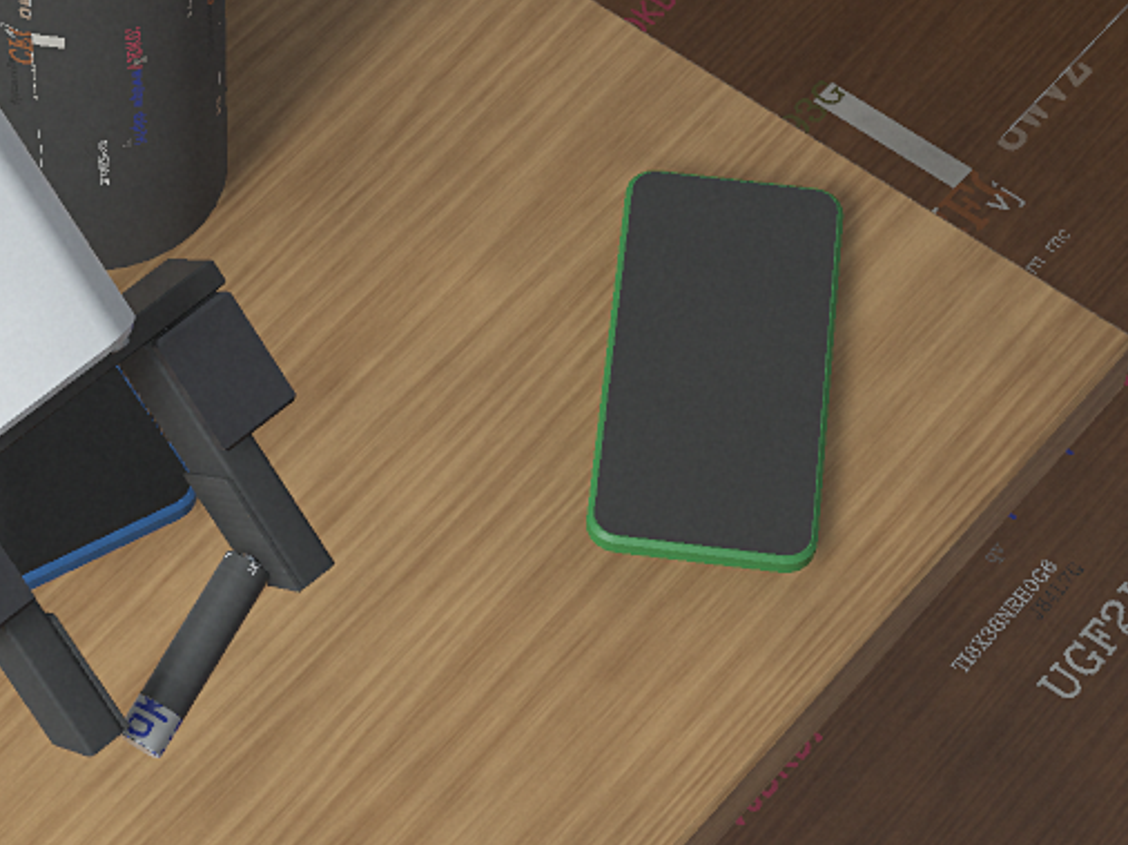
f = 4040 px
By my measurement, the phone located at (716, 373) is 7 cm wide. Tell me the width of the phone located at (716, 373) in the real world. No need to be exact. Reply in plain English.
Measured across, the phone located at (716, 373) comes to 7 cm.
